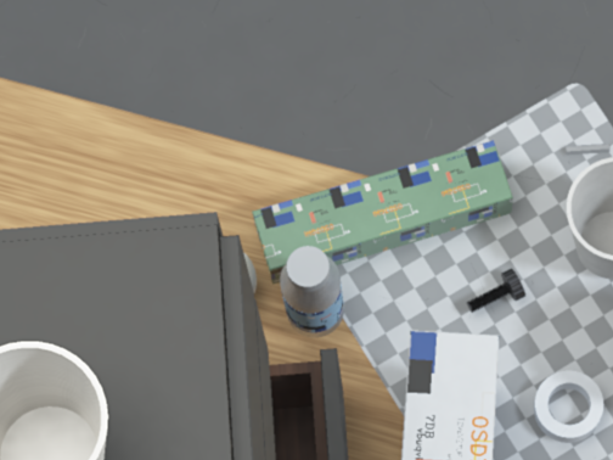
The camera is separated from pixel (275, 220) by 1.86 m.
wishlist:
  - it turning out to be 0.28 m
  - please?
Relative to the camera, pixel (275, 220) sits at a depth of 1.86 m.
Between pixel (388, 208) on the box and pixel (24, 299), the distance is 0.47 m.
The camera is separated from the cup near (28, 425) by 1.42 m.
